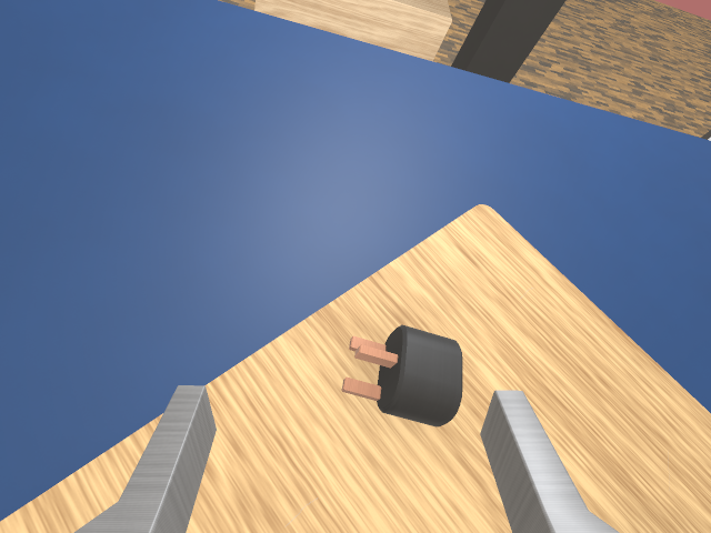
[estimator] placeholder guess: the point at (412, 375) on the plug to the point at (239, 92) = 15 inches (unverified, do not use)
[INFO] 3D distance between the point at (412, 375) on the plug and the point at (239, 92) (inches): 9.4
